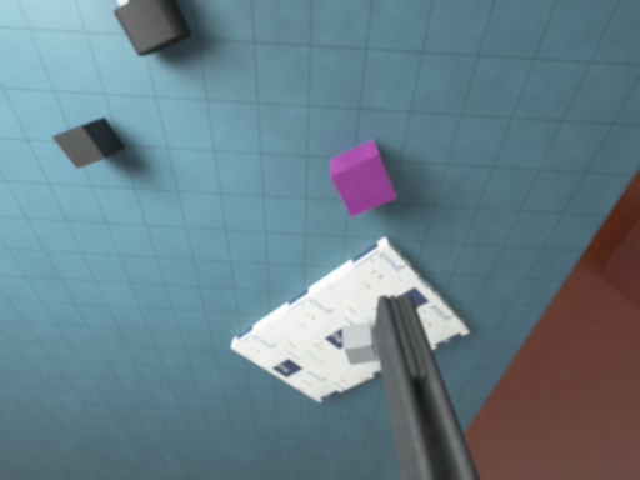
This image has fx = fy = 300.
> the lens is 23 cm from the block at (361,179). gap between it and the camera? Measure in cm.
23 cm
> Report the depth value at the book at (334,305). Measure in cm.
approx. 34.1 cm
